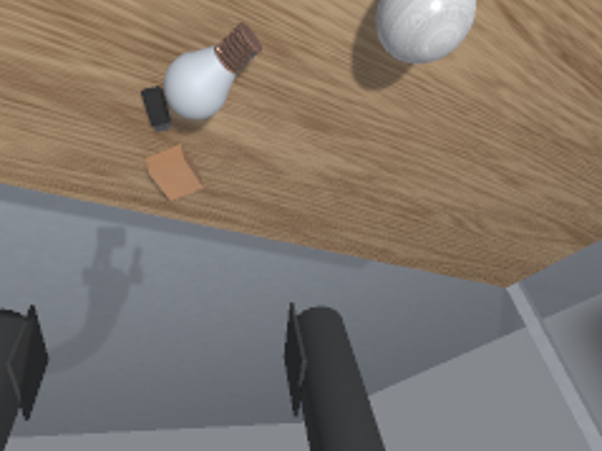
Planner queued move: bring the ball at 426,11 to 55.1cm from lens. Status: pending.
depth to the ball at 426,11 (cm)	37.1
